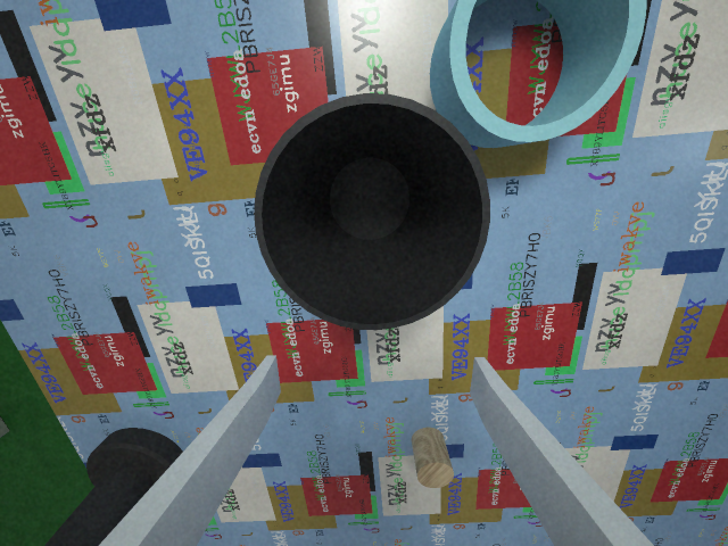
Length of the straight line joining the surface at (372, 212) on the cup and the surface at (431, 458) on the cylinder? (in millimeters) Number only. 221
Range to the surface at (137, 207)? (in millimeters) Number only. 215
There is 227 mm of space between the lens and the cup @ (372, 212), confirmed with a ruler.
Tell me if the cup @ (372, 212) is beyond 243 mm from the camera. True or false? false
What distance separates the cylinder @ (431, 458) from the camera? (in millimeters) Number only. 275
